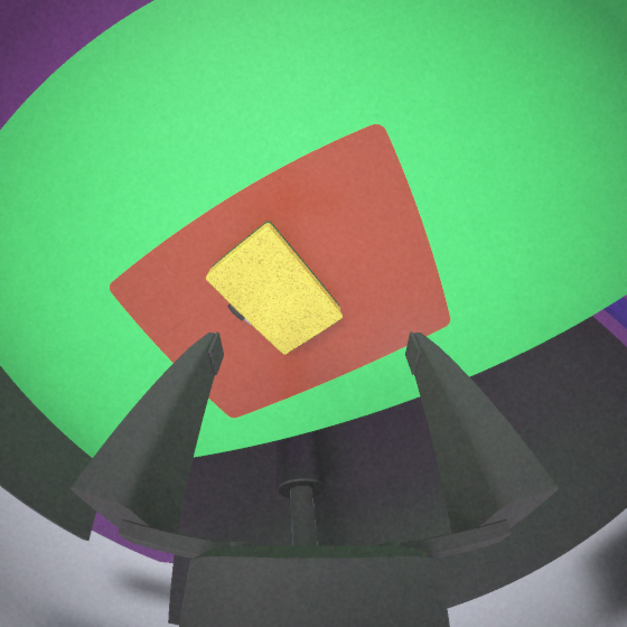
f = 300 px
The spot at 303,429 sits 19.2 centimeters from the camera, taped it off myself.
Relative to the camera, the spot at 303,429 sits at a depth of 19.2 centimeters.
